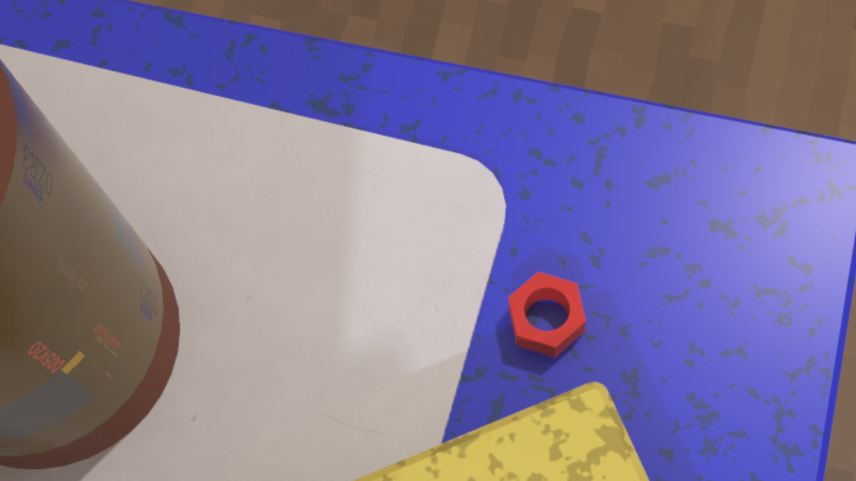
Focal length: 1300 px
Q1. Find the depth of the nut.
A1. 299 mm.

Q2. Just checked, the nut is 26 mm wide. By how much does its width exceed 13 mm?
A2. 13 mm.

